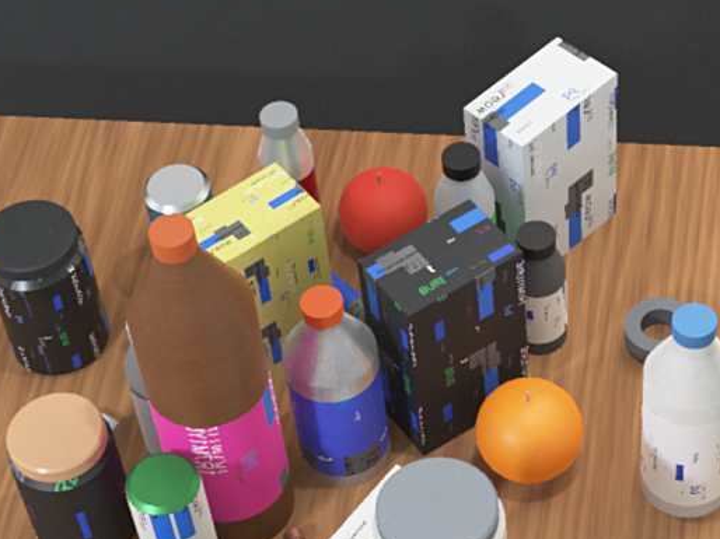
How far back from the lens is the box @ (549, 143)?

5.2 feet

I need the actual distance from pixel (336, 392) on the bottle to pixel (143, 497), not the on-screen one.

0.5 feet

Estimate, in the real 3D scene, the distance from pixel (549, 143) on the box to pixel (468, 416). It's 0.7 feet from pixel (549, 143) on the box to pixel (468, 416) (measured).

0.7 feet

